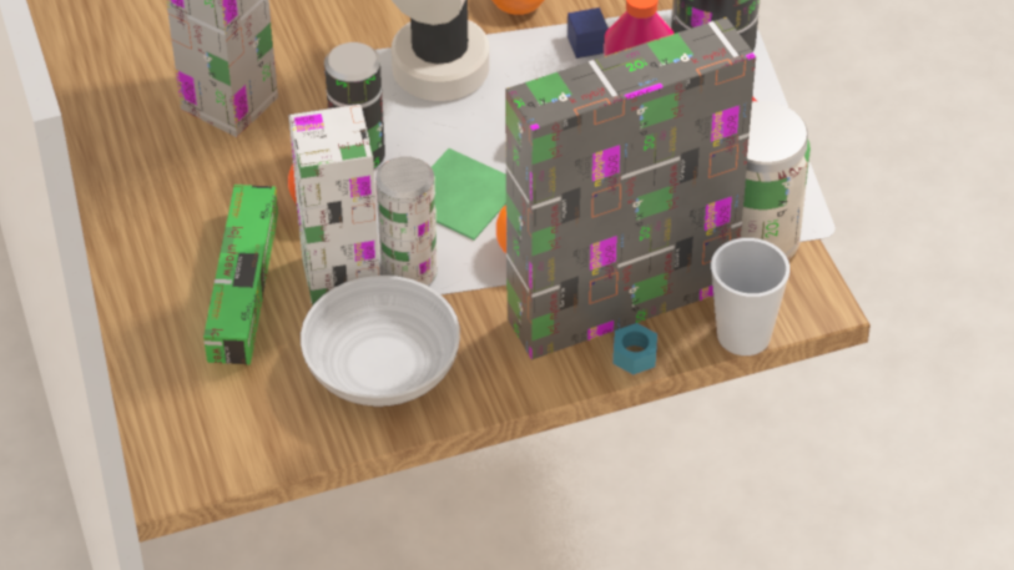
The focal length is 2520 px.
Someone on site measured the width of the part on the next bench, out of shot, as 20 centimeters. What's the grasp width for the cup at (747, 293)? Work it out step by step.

Depth ~ 222.9 cm
Edge pixels: (715, 296), (782, 296)
Size in pixels = 782 - 715 = 67 px
True size = depth * size in pixels / focal length = 222.9 * 67 / 2520 = 5.9 cm
